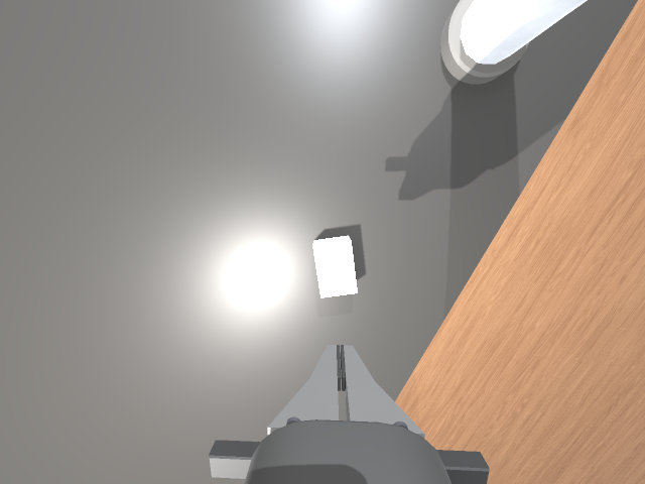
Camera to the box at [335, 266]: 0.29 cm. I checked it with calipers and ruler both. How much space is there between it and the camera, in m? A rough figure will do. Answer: That 0.29 cm doesn't fit this picture. I'd estimate 0.29 m.
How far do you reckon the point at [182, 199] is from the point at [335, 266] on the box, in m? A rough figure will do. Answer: My estimate is 0.22 m.
